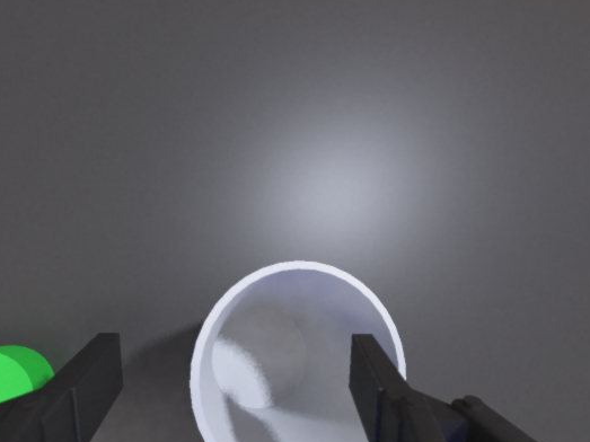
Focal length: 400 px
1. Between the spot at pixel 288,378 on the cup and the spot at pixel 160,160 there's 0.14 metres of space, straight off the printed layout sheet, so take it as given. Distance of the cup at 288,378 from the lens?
0.213 metres
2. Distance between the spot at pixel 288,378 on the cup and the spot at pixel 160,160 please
0.14 metres
